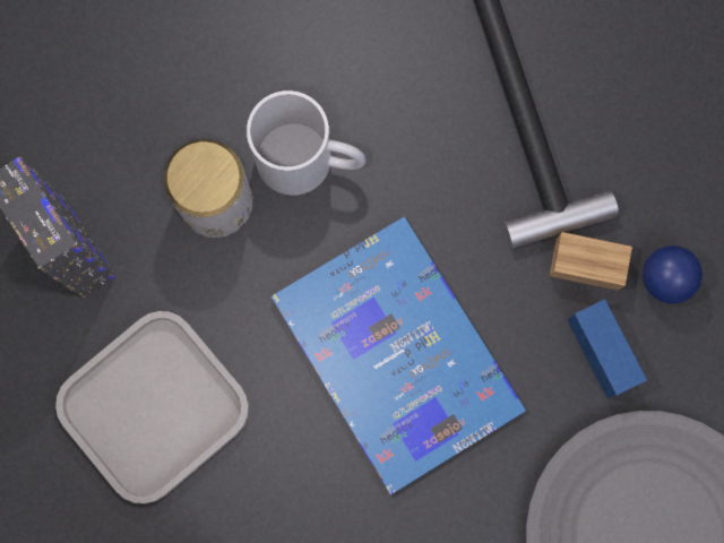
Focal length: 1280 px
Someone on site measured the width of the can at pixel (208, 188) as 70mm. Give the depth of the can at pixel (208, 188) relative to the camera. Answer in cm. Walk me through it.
Actual size = 7.0 cm (as stated)
Edge pixels: (175, 205), (244, 171)
Size in pixels = √((244 − 175)² + (205 − 171)²) = 77 px
Distance = focal length × actual size / size in pixels = 1280 × 7.0 / 77 = 116.4 cm
